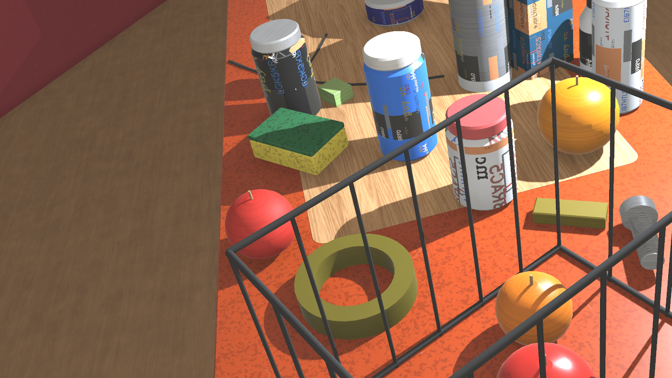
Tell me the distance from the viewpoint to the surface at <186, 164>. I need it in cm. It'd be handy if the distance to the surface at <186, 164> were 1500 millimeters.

246.9

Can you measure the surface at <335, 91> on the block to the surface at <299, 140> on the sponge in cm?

12.6

